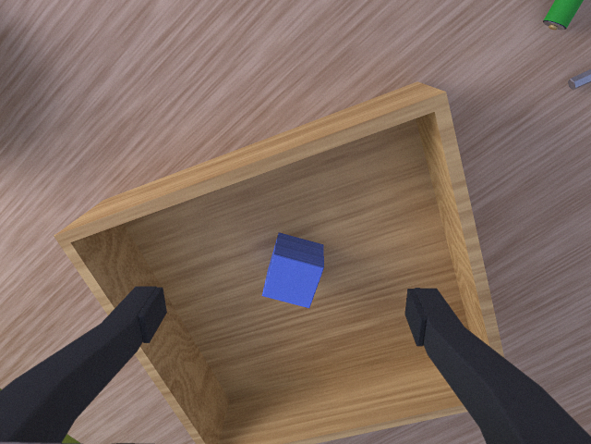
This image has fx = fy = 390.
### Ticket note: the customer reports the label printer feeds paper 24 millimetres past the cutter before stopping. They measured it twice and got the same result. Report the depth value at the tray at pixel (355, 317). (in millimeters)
roughly 253 millimetres

